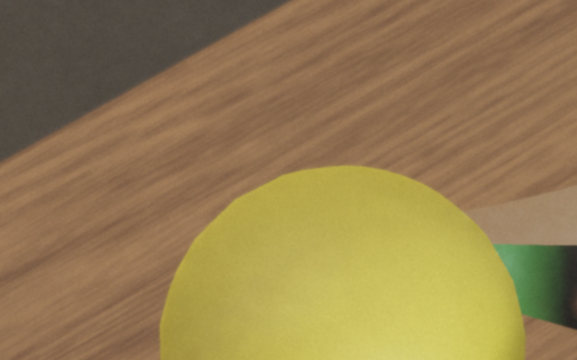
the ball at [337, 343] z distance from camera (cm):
68
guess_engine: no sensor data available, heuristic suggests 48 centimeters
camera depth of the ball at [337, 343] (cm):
68
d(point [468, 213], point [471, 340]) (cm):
7
